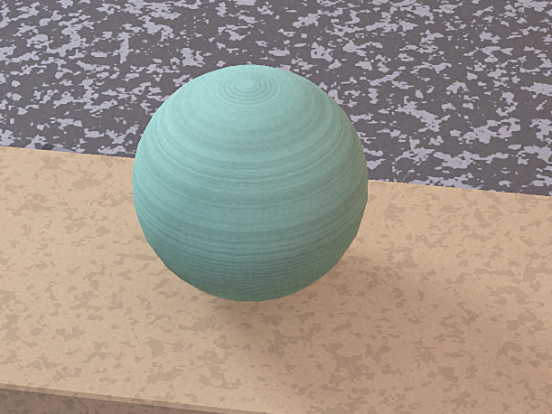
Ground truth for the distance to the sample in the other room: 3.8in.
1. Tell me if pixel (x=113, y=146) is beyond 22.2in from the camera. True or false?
True.
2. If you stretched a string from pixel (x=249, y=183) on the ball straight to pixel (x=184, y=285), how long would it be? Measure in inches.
The distance is about 2in.
